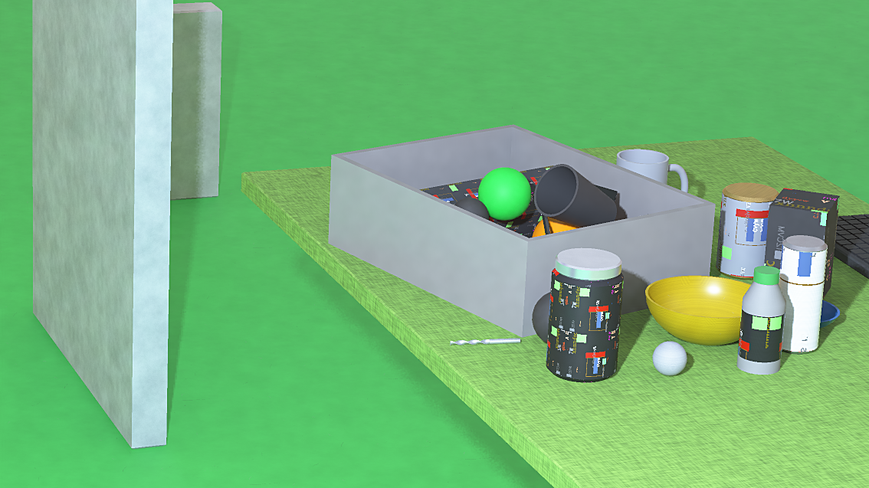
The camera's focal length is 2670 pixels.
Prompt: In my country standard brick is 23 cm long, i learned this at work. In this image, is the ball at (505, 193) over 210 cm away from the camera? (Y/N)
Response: Y

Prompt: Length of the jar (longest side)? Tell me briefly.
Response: 15 cm, roughly.

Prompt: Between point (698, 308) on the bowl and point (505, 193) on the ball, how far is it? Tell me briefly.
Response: Close to 28 cm.

